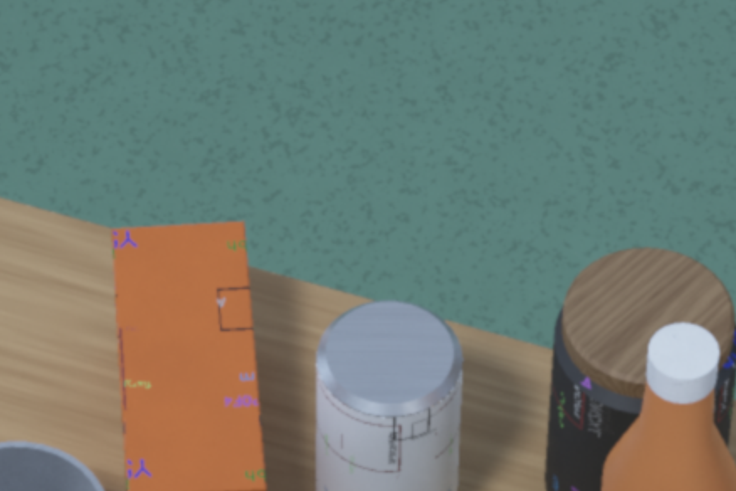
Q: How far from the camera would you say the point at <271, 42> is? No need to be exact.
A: roughly 3.5 metres
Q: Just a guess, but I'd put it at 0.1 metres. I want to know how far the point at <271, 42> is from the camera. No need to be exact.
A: roughly 3.5 metres
